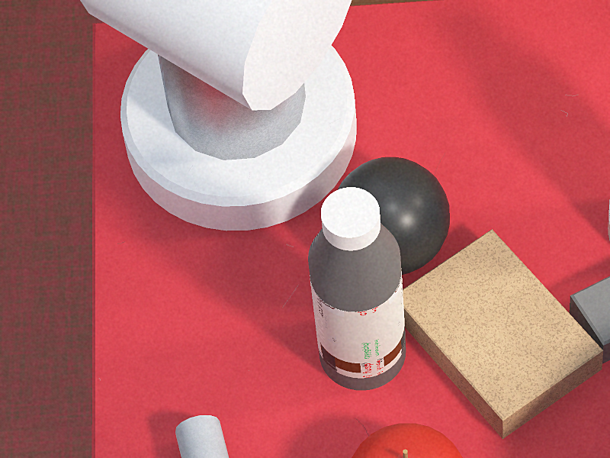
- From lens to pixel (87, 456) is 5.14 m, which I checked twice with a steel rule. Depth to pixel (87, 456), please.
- 5.14 m
